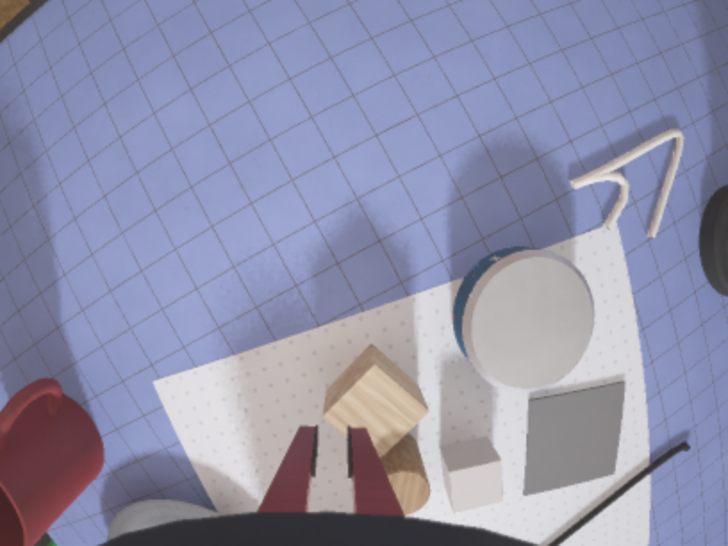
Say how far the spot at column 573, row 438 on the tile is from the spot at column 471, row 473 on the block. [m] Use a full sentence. From the spot at column 573, row 438 on the tile to the spot at column 471, row 473 on the block it is 0.091 m.
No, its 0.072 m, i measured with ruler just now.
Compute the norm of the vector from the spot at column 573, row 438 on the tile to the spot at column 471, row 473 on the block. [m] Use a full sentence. The segment joining the spot at column 573, row 438 on the tile and the spot at column 471, row 473 on the block has a length of 0.072 m.
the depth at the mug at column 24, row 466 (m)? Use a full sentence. The depth at the mug at column 24, row 466 is 0.154 m.
